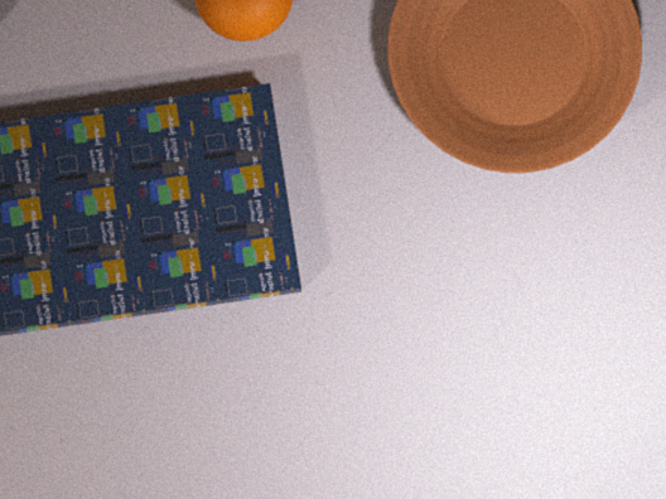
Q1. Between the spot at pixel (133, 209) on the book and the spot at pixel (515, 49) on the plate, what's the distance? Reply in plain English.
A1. 0.33 meters or so.

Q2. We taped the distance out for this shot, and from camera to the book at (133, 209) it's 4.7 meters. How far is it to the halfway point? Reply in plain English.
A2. It works out to 2.35 meters.

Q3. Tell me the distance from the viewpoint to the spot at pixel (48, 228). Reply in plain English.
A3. It's 4.7 meters away.

